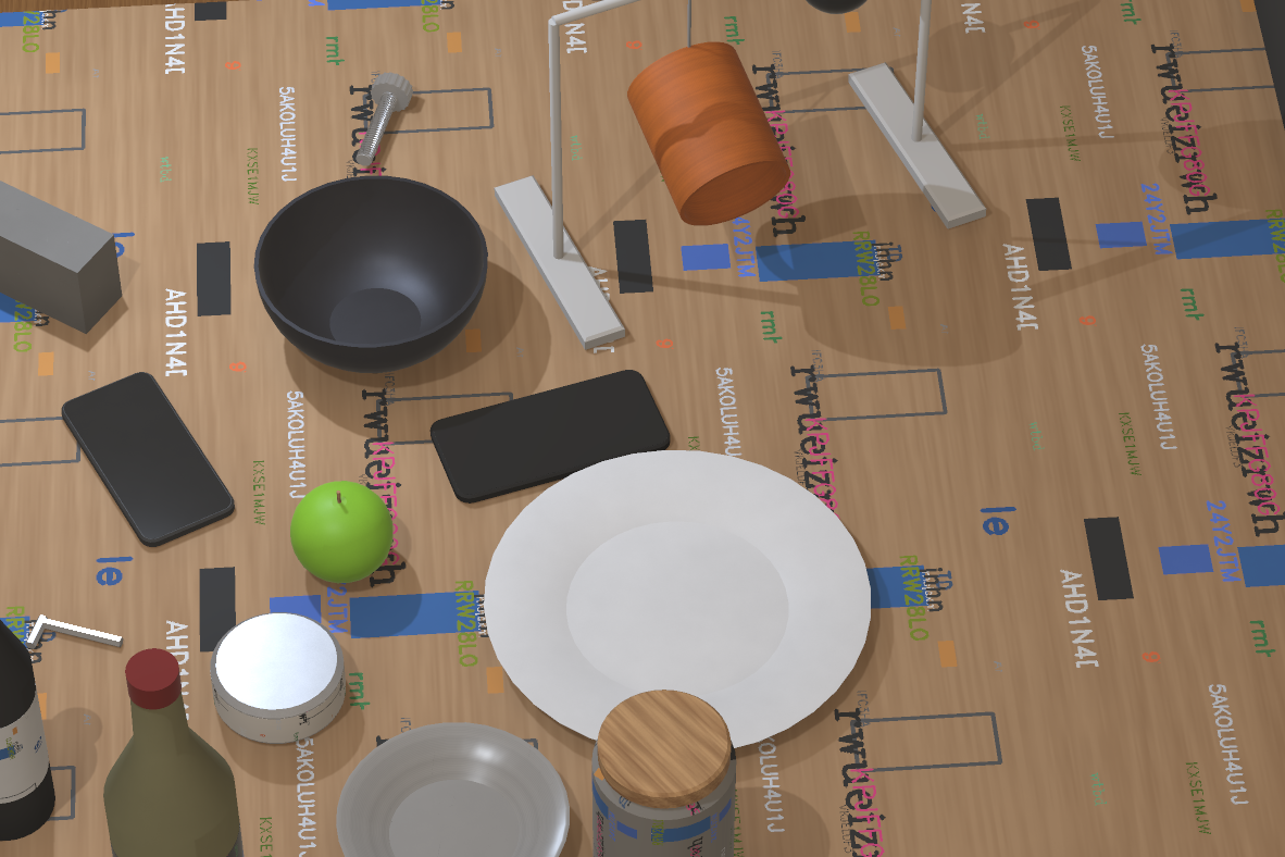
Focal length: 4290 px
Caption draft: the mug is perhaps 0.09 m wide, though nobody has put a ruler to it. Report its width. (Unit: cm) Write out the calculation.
Distance: about 288.3 cm
Edges: (655, 157), (762, 109)
Span in pixels = sqrt((762 - 655)^2 + (157 - 109)^2) = 117 px
True span = distance * span in pixels / focal length = 288.3 * 117 / 4290 = 7.9 cm
